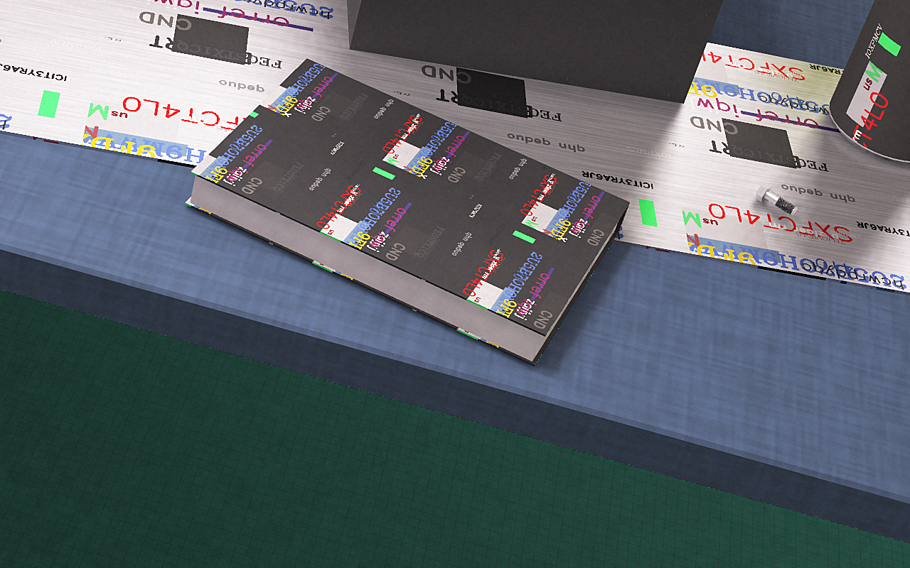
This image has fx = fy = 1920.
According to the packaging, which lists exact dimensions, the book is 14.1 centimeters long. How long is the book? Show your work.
Real span ≈ 14.1 cm (given)
There's nothing to calculate: the length is 14.1 cm.
